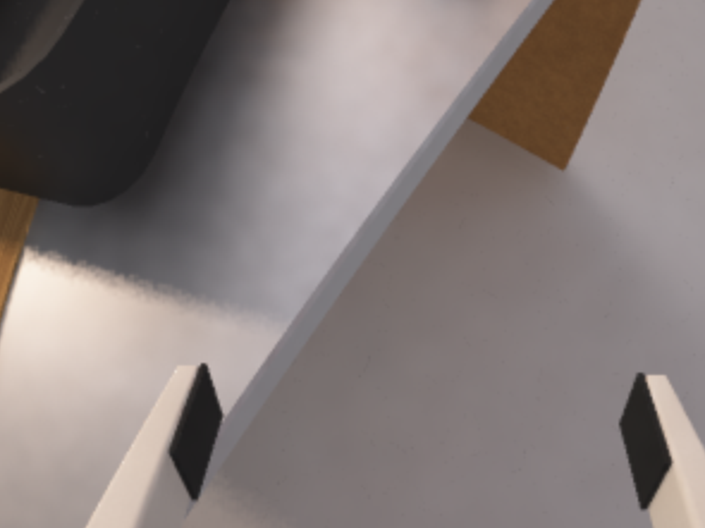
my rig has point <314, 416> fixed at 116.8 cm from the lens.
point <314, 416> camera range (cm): 116.8
